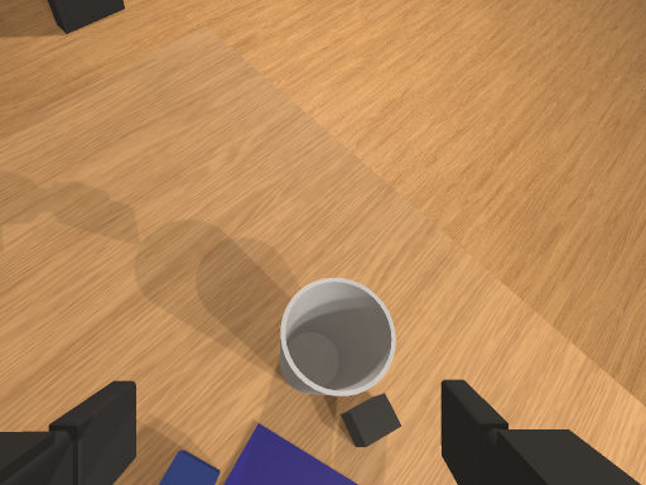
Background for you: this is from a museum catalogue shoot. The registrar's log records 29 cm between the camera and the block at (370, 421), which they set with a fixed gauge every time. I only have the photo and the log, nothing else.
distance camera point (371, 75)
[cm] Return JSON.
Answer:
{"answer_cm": 165.3}
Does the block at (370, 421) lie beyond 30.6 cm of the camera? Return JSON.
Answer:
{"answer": false}
